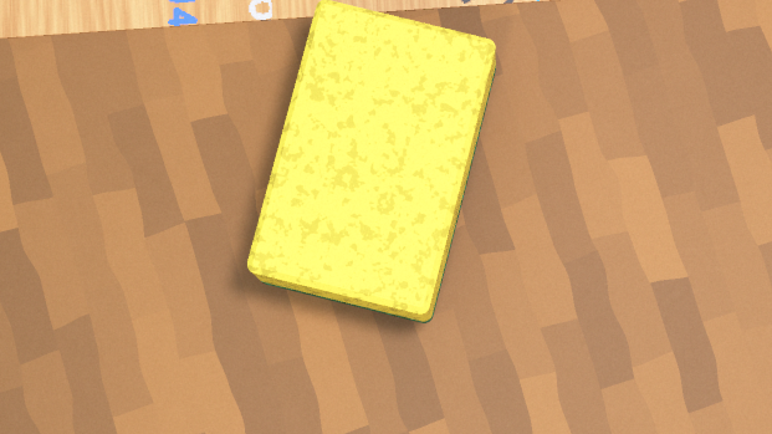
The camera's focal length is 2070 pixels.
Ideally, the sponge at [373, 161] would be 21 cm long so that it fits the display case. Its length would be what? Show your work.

Depth ≈ 67.3 cm
Opposite edges: (337, 301), (408, 20)
Size in pixels = √((408 - 337)² + (301 - 20)²) = 290 px
True size = depth · size in pixels / focal length = 67.3 · 290 / 2070 = 9.4 cm
